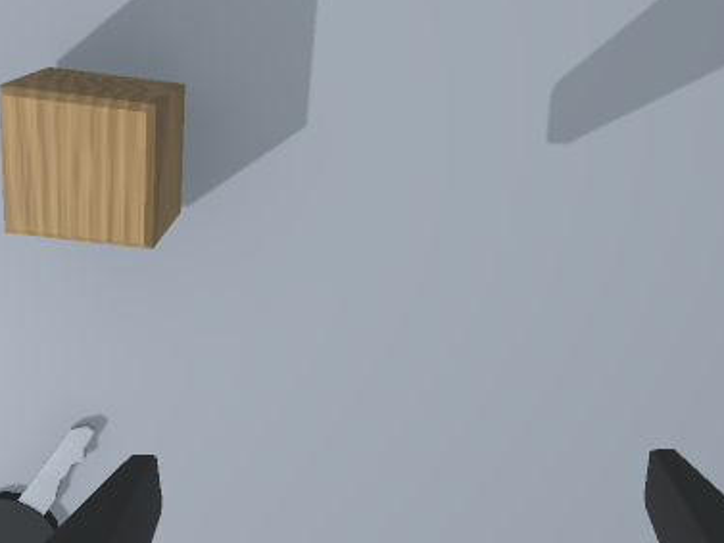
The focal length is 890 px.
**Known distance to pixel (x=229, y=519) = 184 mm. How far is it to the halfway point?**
92 mm.

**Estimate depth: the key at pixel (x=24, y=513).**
181 mm.

